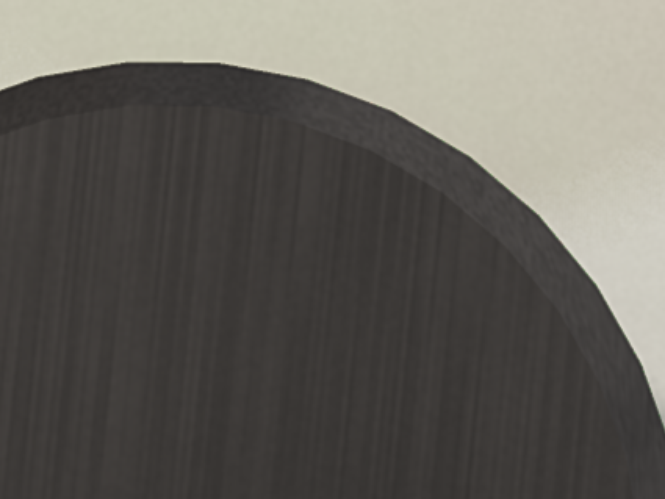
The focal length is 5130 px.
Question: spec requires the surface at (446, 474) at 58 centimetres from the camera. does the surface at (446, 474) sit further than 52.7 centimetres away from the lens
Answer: no

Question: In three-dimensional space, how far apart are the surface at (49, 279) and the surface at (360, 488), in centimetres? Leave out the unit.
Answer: 3

